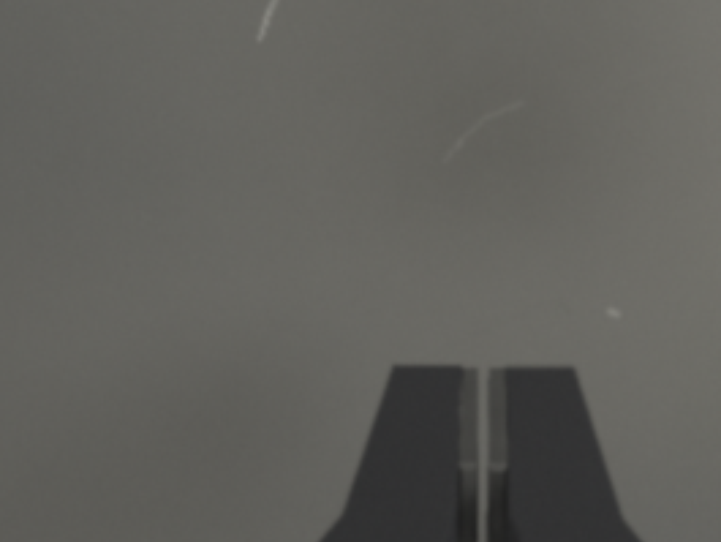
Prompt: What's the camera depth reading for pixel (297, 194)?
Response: 150 mm.

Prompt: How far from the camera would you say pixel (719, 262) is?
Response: 145 mm.

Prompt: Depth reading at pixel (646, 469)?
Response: 160 mm.

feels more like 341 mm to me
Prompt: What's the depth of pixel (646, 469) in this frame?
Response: 160 mm.

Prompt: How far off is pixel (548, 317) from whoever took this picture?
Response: 152 mm.

